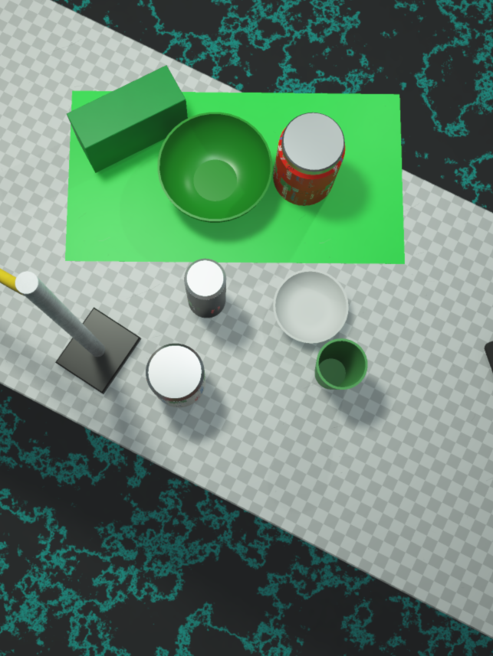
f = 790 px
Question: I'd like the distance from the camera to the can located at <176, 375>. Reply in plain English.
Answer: The depth at the can located at <176, 375> is 99 cm.

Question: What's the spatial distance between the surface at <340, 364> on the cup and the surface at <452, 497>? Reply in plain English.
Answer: The straight-line distance between the surface at <340, 364> on the cup and the surface at <452, 497> is 23.5 cm.

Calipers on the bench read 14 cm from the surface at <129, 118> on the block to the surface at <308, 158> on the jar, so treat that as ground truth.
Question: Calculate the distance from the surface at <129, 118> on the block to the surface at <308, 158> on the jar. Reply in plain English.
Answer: As the crow flies, the surface at <129, 118> on the block to the surface at <308, 158> on the jar is 14 cm.

